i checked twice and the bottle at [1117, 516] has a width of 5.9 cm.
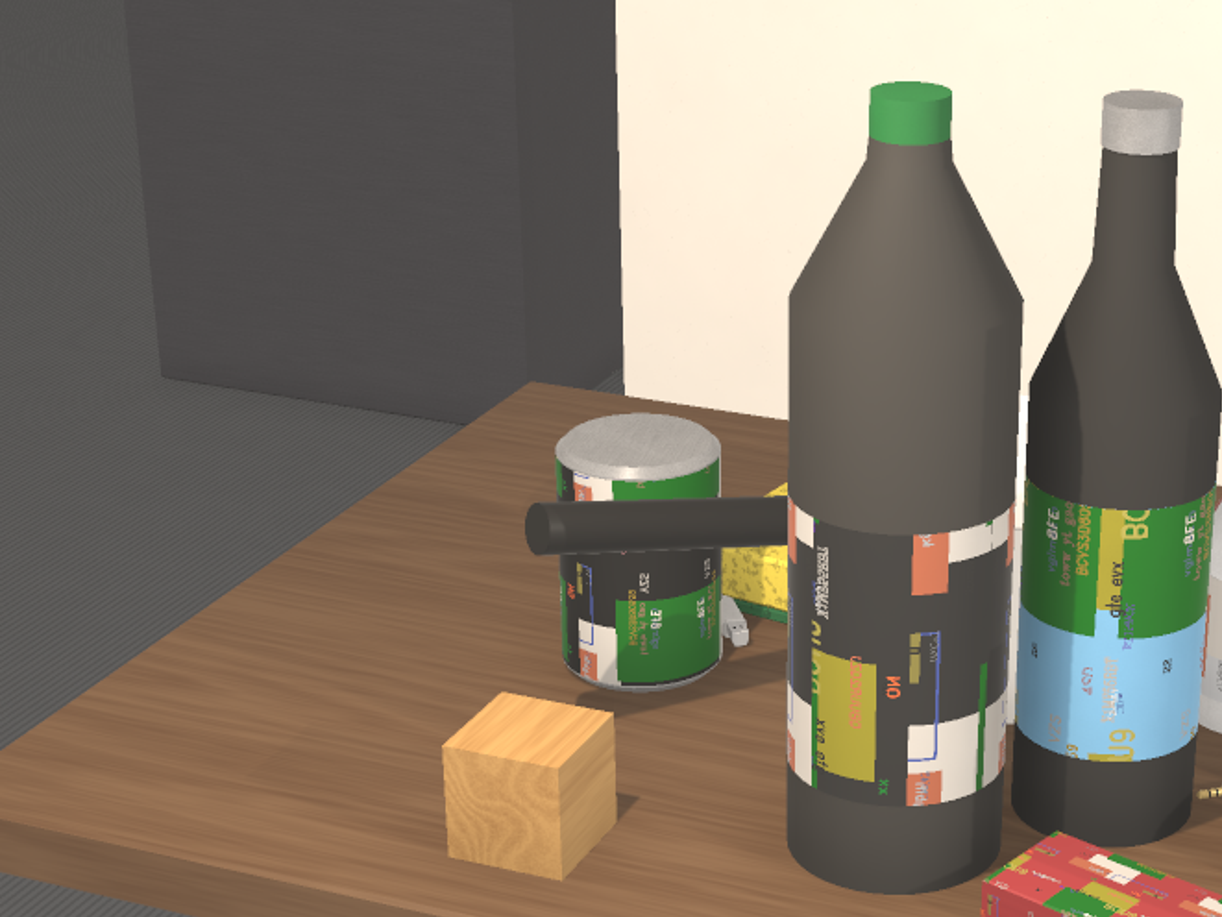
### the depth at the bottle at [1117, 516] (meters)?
0.827 m

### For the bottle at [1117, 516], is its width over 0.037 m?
Yes

